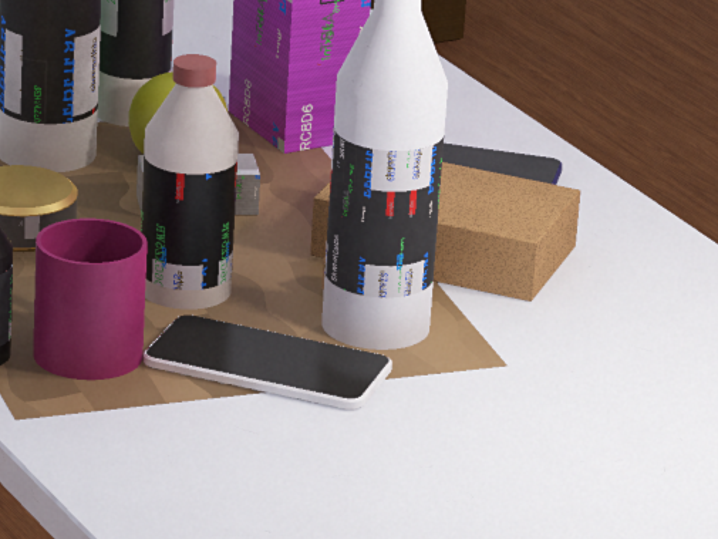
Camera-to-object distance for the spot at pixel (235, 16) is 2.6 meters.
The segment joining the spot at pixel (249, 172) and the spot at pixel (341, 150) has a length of 0.2 meters.
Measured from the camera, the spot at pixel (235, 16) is 2.6 meters away.
